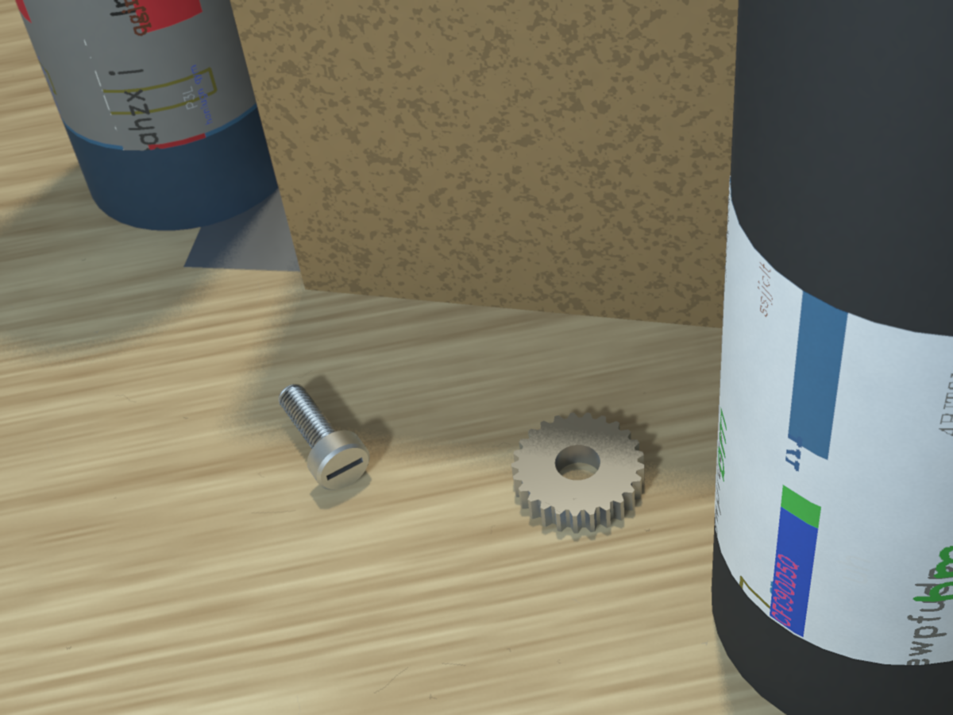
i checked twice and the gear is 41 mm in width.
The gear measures 41 mm across.
